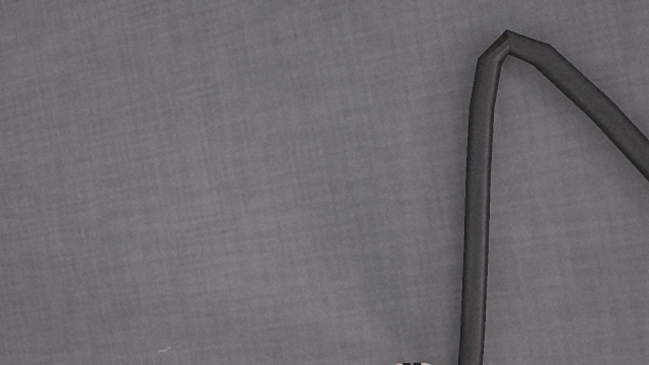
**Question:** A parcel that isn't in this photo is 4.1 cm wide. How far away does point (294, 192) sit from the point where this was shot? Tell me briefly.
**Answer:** 14.6 cm.

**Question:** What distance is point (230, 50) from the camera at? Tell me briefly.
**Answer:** It's roughly 14.9 cm from the lens.

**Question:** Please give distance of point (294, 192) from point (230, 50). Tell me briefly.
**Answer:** About 4.6 cm apart.

